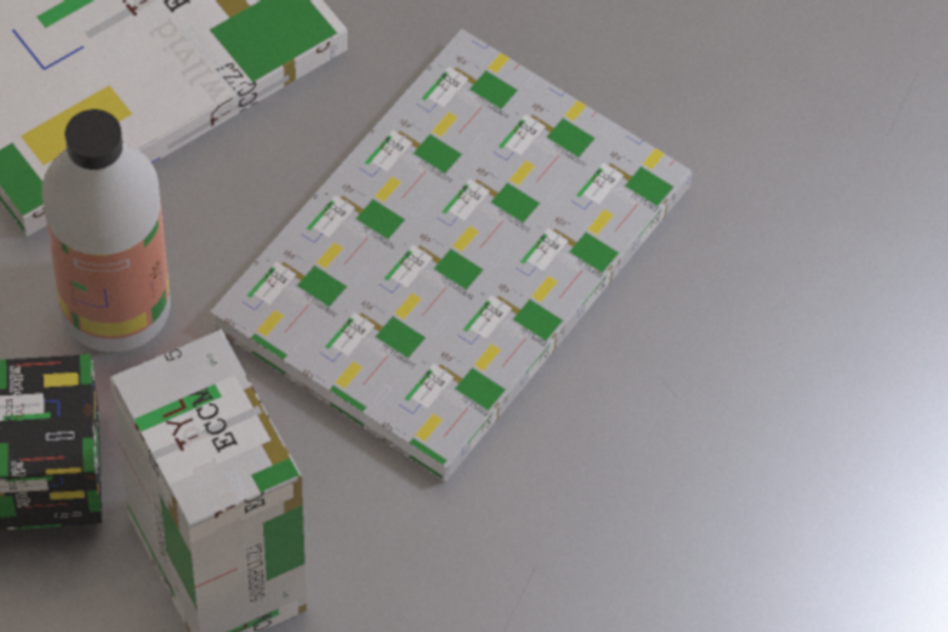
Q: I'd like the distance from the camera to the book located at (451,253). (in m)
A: Approximately 1.99 metres
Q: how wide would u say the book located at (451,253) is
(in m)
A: Approximately 0.17 metres
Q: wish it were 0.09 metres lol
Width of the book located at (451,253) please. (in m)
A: Approximately 0.17 metres
